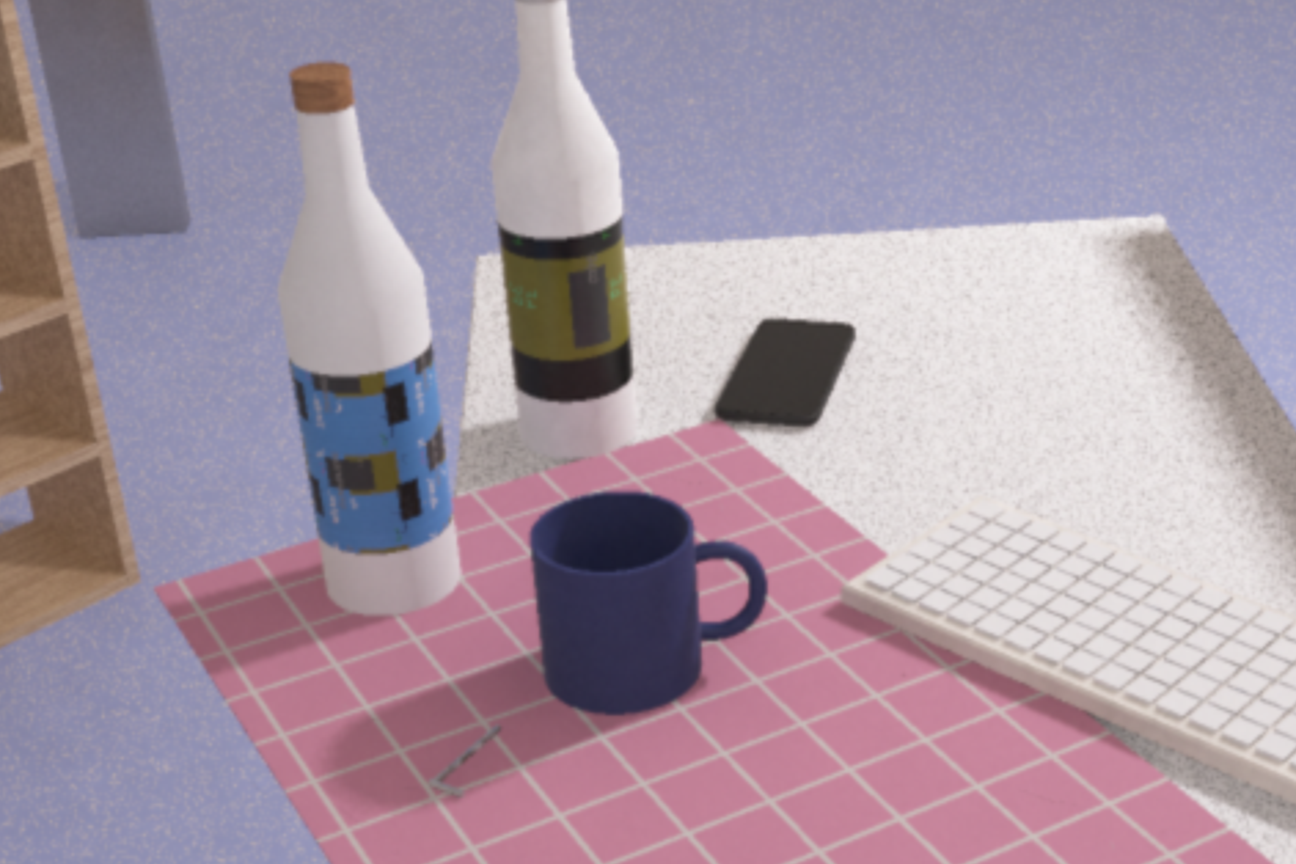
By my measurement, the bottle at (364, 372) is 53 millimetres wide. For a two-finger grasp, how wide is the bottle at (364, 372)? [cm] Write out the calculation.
Actual size ≈ 5.3 cm (given)
Answer: 5.3 cm
